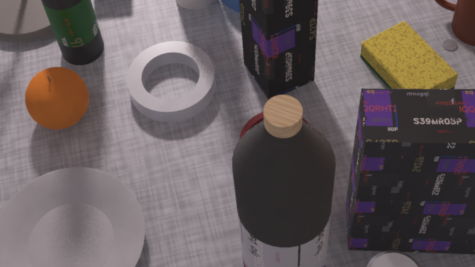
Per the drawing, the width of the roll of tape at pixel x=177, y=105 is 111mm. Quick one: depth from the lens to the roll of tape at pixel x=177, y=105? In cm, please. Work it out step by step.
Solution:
Real size ≈ 11.1 cm (as stated)
Edges: (129, 91), (214, 72)
Apparent size = √((214 - 129)² + (91 - 72)²) = 87 px
Focal length ≈ 750 px
Depth = focal length · real size / apparent size = 750 · 11.1 / 87 = 95.7 cm
